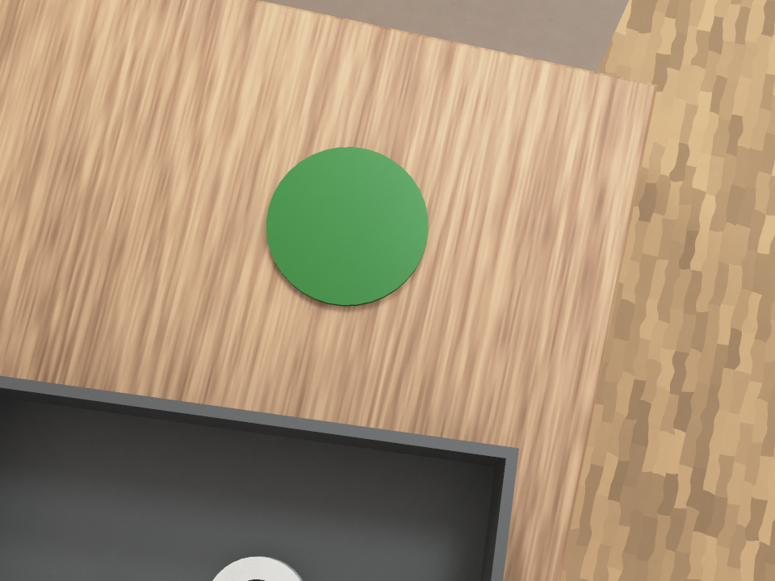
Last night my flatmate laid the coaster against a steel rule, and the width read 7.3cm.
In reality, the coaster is 7.3cm wide.
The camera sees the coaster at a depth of 62.9cm.
